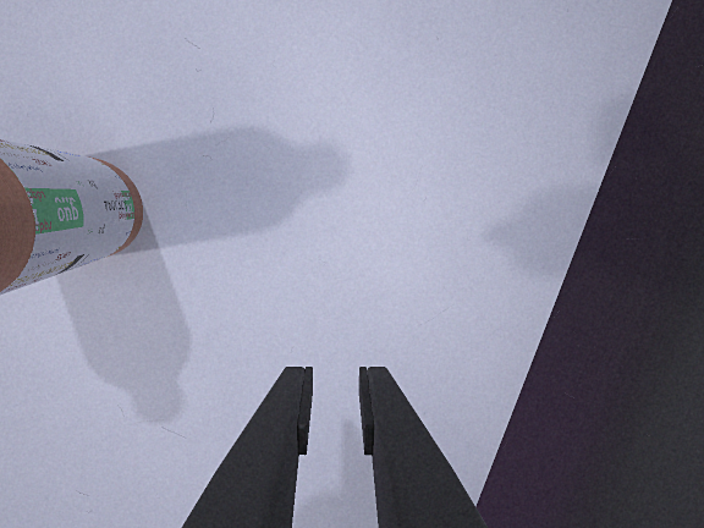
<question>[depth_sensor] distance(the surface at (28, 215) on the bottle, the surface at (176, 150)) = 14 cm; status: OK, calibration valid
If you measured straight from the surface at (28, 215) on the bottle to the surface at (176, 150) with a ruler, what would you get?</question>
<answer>According to the information above, 14 cm.</answer>
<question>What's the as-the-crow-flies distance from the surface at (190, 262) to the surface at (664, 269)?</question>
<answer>It comes to 44 cm.</answer>
